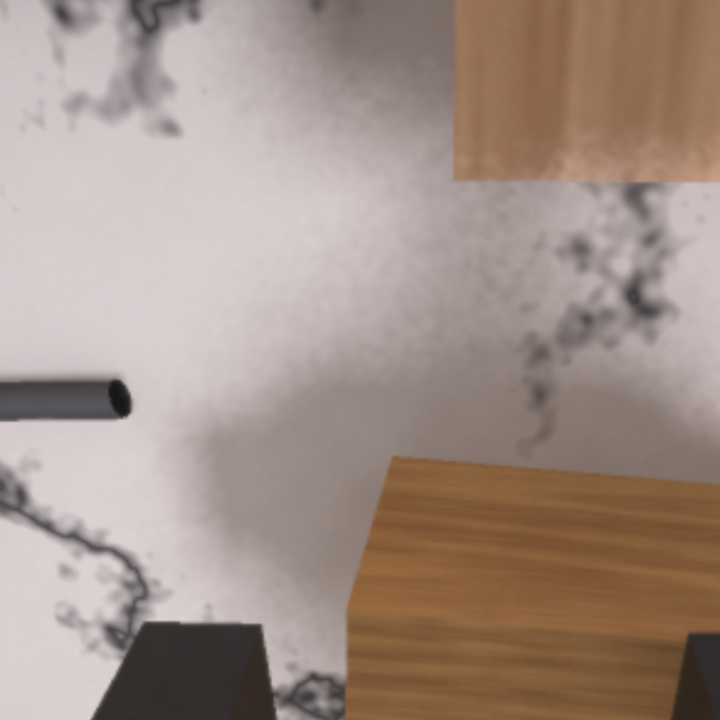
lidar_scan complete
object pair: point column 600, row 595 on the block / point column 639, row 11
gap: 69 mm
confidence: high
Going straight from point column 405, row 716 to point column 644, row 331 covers 70 mm.
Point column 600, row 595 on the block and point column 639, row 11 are 69 mm apart.
